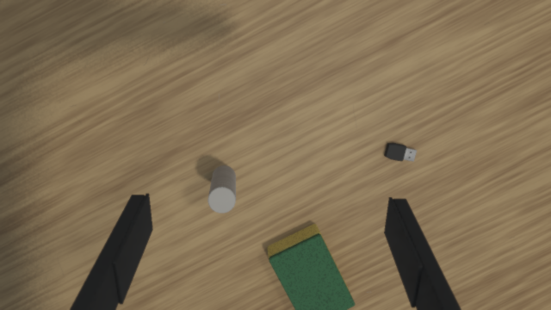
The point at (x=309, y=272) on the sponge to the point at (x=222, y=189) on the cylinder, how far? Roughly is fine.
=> 14 cm
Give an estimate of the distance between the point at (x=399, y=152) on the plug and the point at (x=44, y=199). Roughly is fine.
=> 35 cm
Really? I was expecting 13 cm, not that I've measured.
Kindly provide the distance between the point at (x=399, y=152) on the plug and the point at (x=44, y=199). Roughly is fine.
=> 35 cm
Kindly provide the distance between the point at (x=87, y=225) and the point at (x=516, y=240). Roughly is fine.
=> 45 cm
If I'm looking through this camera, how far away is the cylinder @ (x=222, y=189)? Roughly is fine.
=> 40 cm
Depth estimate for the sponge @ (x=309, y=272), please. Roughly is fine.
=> 47 cm
